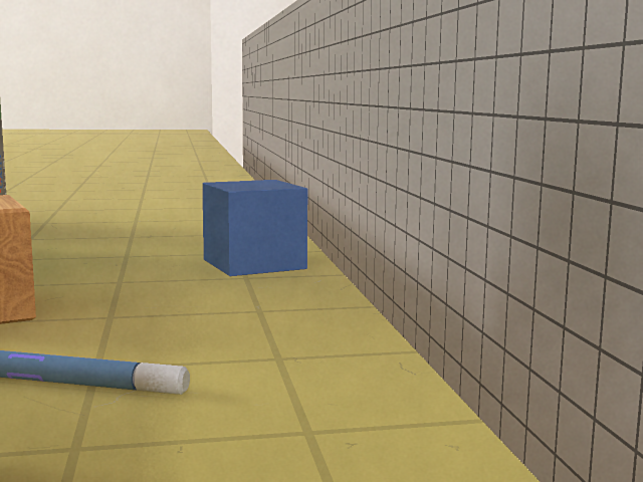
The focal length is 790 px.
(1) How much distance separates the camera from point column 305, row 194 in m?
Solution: approx. 0.37 meters
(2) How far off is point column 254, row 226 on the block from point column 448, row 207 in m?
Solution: approx. 0.15 meters
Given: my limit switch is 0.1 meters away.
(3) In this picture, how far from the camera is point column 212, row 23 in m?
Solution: approx. 2.64 meters
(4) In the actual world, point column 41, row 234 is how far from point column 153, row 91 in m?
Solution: approx. 1.31 meters
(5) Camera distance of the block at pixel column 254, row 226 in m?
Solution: approx. 0.36 meters
